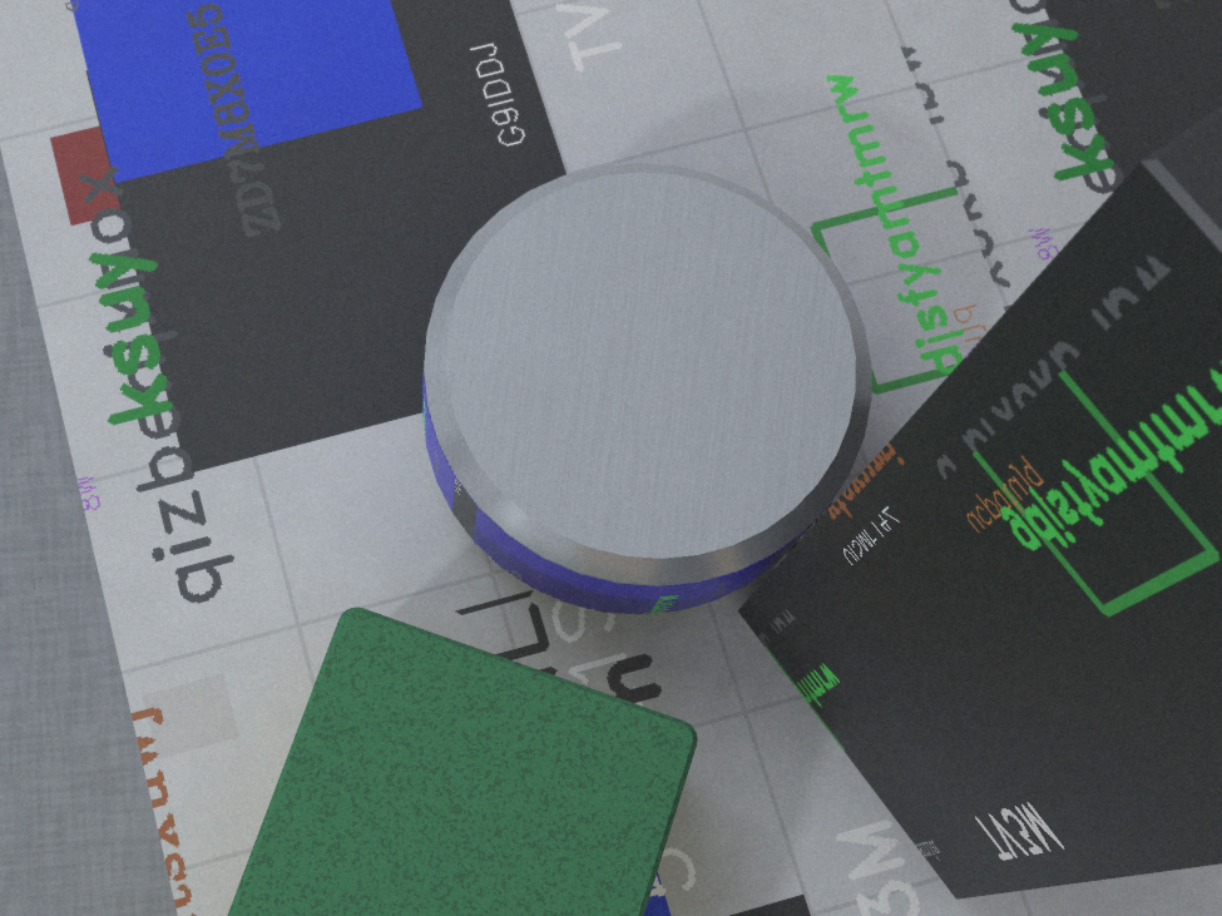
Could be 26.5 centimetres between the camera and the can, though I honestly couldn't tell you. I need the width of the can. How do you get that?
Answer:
Depth: about 31.6 cm
Edges: (424, 389), (870, 389)
Apparent size = 870 - 424 = 446 px
Focal length: about 1680 px
Physical size = depth * apparent size / focal length = 31.6 * 446 / 1680 = 8.4 cm
